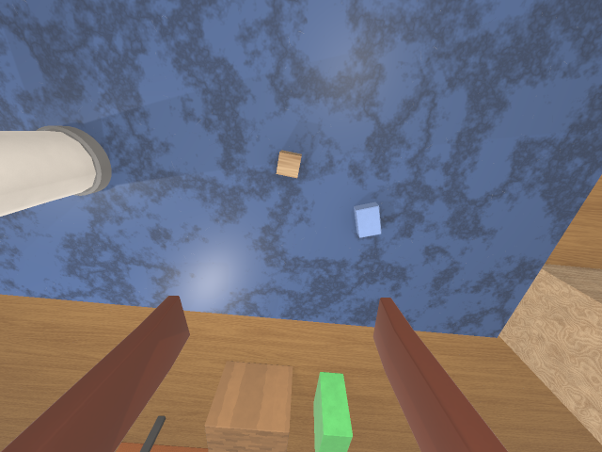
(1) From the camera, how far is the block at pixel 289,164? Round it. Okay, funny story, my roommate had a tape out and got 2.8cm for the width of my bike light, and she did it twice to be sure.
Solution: 28cm
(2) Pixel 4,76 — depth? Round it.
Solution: 27cm
